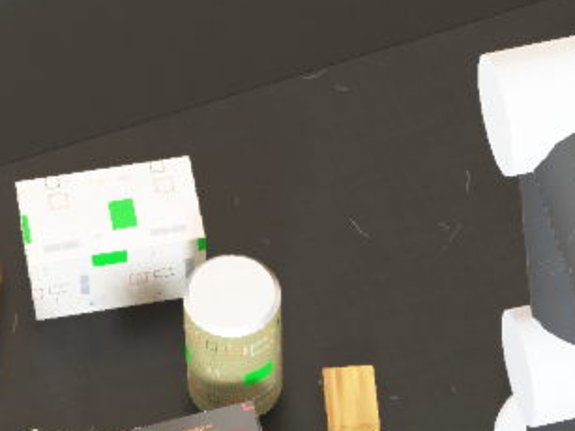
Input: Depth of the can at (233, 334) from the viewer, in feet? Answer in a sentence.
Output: The depth is 7.2 feet.
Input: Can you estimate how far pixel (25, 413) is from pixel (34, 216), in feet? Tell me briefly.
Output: Straight line: 0.5 feet.
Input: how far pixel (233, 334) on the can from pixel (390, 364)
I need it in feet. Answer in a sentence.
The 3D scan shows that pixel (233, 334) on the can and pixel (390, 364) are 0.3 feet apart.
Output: The stated value is 0.3 feet.
